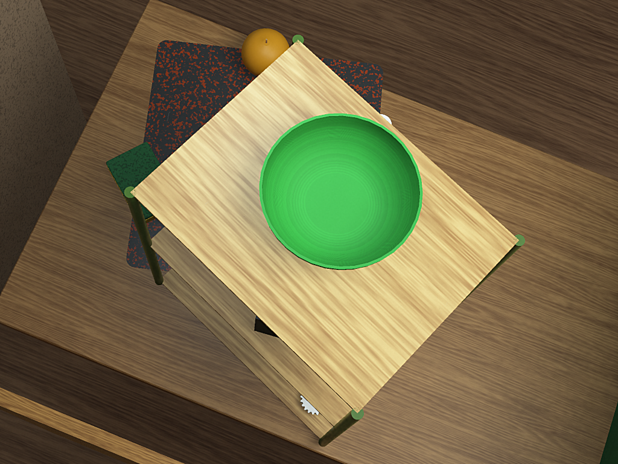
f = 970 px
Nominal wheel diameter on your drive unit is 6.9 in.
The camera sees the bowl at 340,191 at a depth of 42.3 in.
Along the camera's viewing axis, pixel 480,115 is 97 in out.
